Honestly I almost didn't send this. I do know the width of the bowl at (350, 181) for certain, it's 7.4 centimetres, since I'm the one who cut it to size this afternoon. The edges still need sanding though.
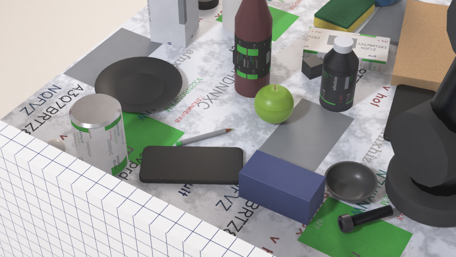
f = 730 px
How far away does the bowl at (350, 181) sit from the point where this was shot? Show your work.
True size = 7.4 cm (from the question)
Endpoints: (325, 181), (377, 181)
Size in pixels = 377 − 325 = 52 px
Depth = focal length × true size ÷ size in pixels = 730 × 7.4 ÷ 52 = 103.9 cm
